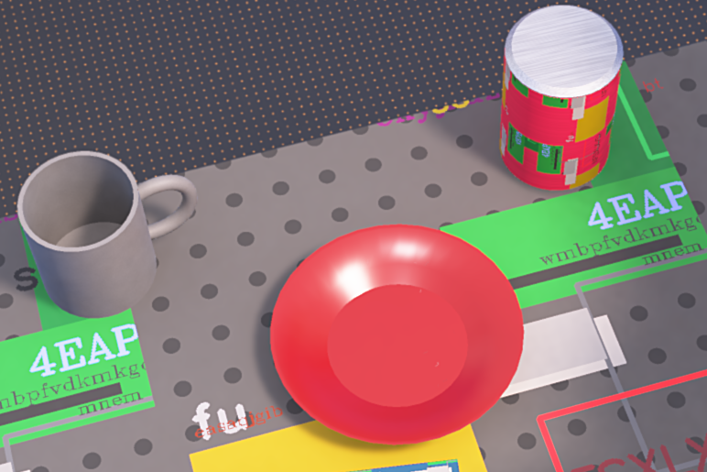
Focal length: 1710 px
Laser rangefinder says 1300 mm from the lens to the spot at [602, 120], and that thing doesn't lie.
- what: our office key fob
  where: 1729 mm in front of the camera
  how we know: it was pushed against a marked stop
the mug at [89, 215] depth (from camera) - 1351 mm
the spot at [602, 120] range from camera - 1300 mm
